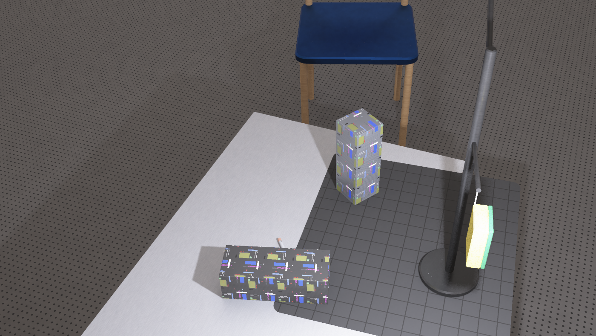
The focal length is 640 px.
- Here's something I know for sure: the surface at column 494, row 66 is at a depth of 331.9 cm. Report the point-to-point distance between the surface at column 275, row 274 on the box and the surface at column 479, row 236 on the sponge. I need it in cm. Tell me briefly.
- It comes to 46.4 cm.
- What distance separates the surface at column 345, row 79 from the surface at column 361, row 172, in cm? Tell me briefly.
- I get 181.8 cm.
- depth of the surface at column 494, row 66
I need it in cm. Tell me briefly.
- It's 331.9 cm away.
